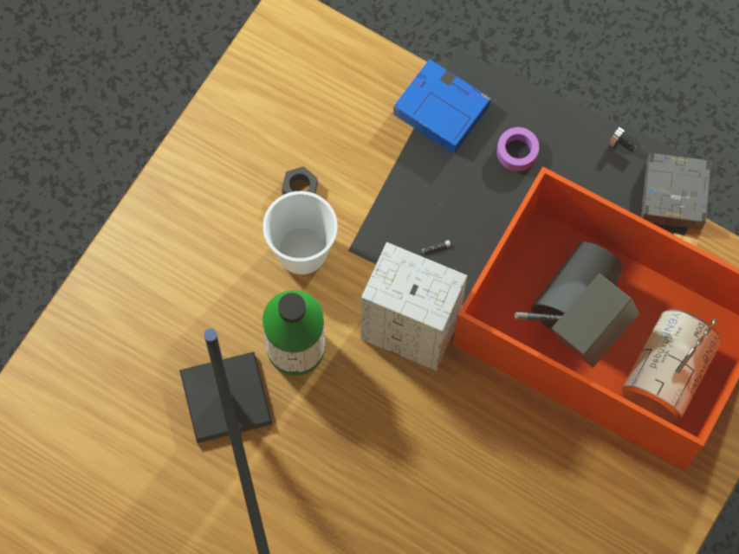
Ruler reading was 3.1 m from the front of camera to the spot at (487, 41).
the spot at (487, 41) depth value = 3.1 m
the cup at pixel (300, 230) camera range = 2.22 m
